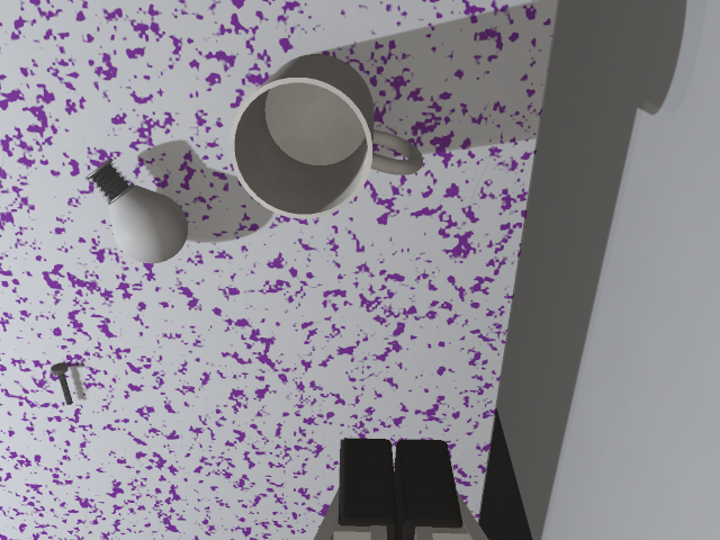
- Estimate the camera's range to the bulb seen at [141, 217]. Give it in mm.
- 450 millimetres
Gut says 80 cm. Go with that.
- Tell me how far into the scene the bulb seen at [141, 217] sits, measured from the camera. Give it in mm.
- 450 millimetres
